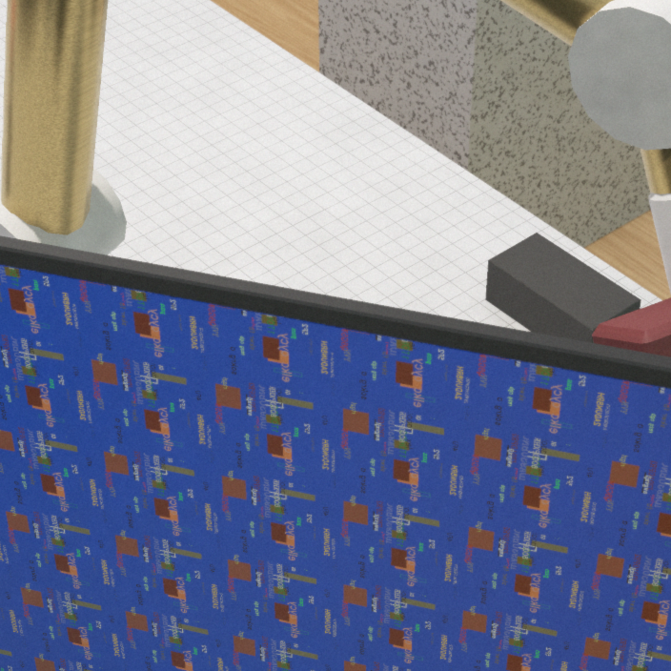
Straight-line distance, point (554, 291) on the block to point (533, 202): 128 cm.
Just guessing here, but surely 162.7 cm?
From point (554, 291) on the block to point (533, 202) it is 128 cm.
